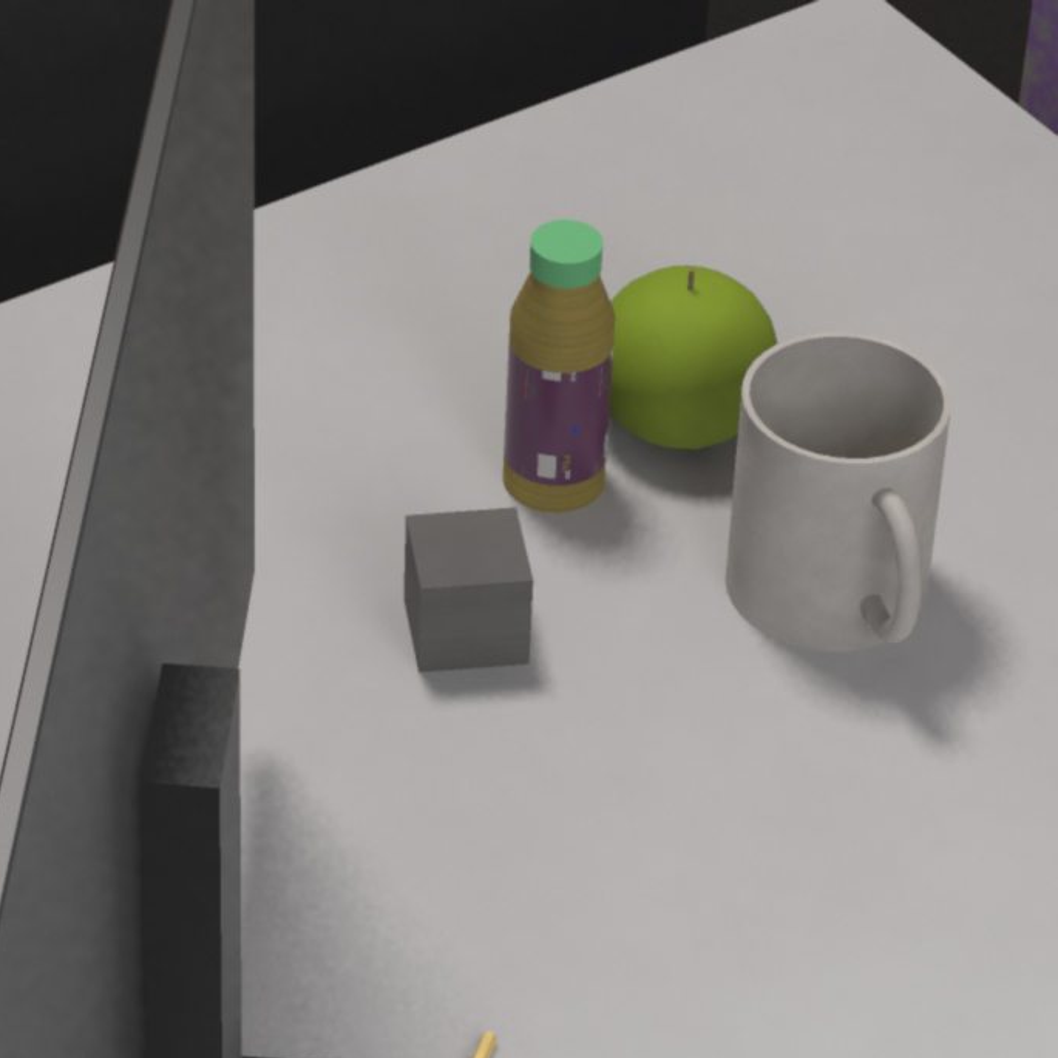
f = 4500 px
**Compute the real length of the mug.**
0.13 meters

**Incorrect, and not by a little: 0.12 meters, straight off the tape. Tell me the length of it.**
0.12 meters

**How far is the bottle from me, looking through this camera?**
1.72 meters

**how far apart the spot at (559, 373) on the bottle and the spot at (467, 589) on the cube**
0.1 meters

